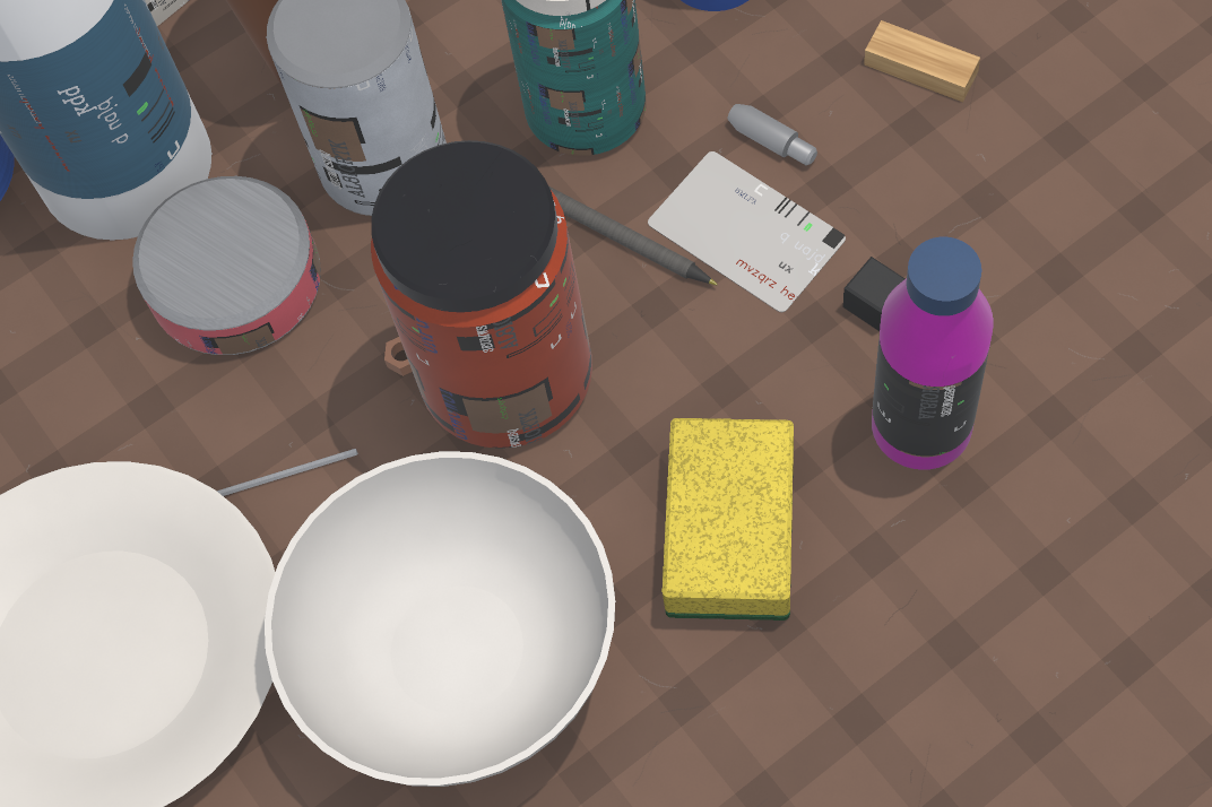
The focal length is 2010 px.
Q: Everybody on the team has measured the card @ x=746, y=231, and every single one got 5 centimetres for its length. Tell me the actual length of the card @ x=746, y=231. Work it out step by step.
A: Physical size = 5.0 cm (from the question)
Answer: 5.0 cm
